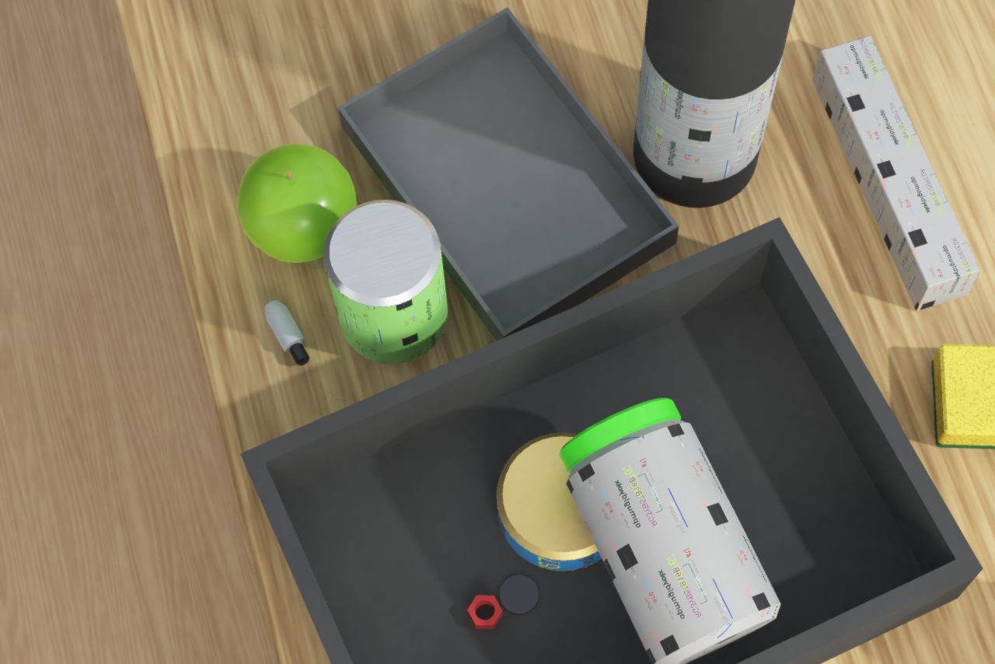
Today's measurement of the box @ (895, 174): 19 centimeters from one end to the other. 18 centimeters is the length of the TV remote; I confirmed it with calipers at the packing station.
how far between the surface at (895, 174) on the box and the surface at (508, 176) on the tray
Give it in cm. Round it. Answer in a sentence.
A string stretched from the surface at (895, 174) on the box to the surface at (508, 176) on the tray would measure 26 centimeters.
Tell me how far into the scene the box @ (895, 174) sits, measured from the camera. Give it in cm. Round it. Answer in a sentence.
The z-distance from the camera to the box @ (895, 174) is 123 centimeters.
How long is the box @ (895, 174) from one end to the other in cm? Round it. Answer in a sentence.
The true length of the box @ (895, 174), not its pixel size, is 19 centimeters.
